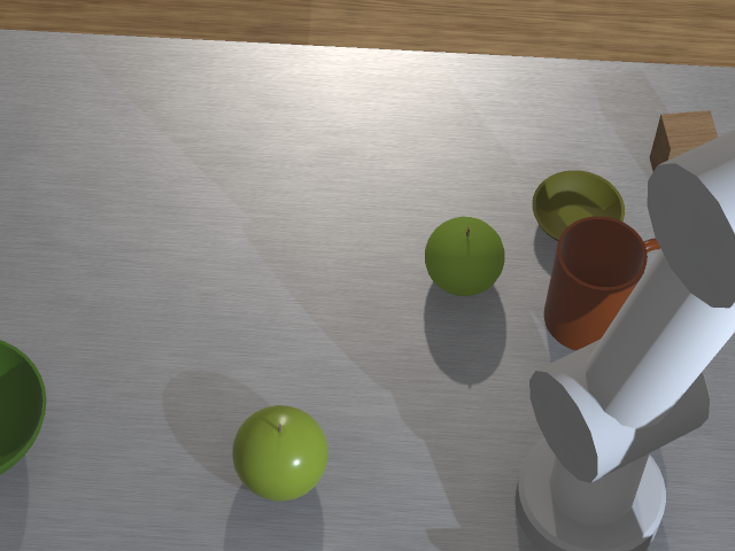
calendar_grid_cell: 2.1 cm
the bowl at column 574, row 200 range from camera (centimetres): 166.8
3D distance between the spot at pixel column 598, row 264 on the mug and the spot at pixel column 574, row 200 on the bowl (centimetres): 9.5
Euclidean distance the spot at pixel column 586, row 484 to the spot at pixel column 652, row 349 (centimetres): 23.9
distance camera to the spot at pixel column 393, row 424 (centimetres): 153.5
